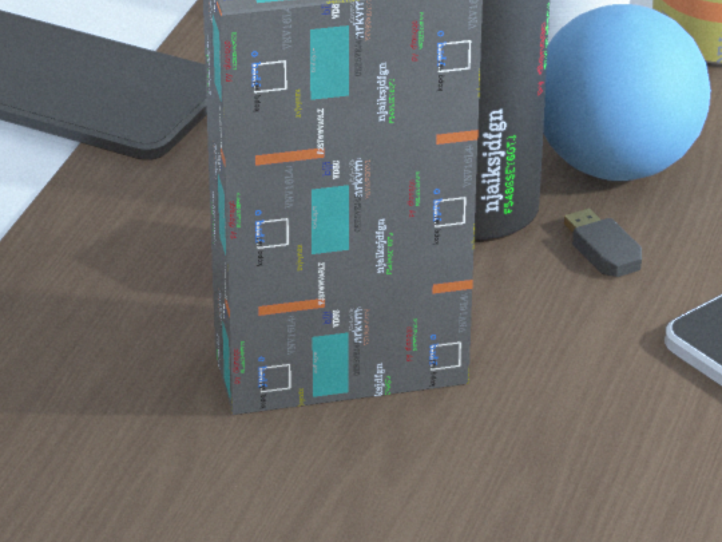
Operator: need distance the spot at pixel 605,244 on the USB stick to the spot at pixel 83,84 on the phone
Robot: ~249 mm
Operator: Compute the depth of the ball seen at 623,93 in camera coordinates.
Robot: ~1056 mm
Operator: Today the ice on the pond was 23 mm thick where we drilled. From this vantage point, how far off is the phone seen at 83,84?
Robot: ~1149 mm
